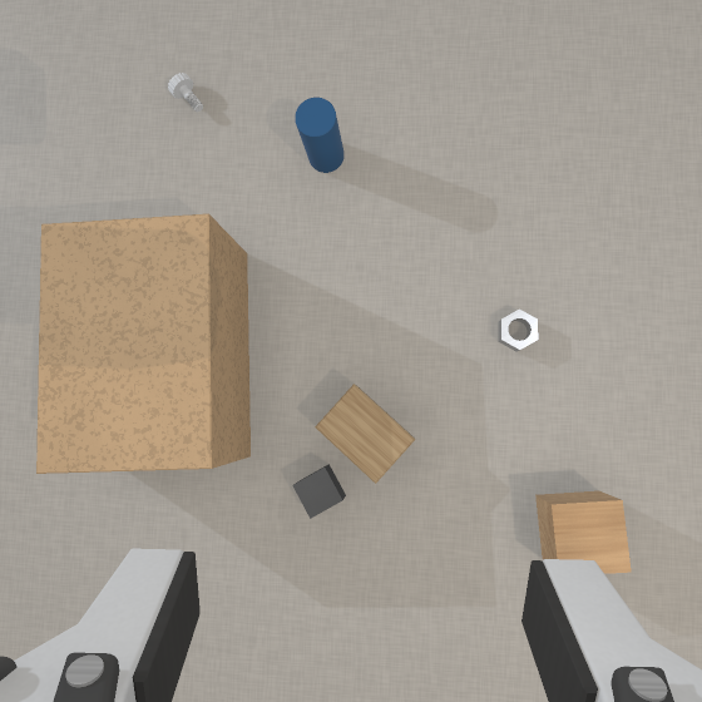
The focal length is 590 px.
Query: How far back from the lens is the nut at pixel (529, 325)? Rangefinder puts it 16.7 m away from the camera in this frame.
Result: It looks closer to 16.7 in, so I'd double-check that 16.7 m.
